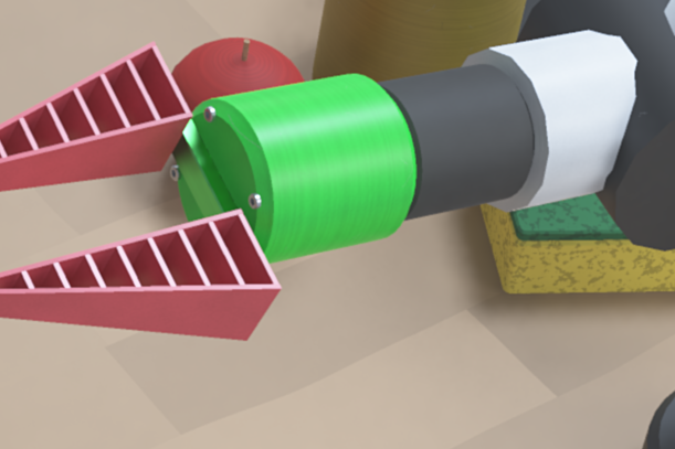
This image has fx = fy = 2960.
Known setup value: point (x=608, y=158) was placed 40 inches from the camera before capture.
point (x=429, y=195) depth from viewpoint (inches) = 38.7
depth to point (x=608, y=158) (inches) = 40
